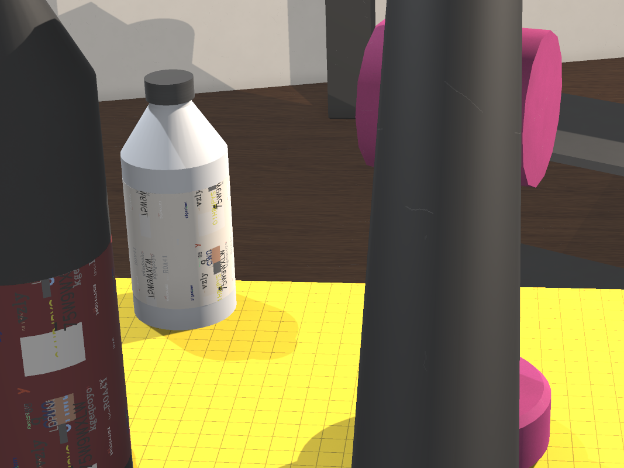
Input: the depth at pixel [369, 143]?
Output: about 0.706 m
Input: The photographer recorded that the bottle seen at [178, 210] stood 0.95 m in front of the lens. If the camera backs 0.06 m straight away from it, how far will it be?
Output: 1.01 m
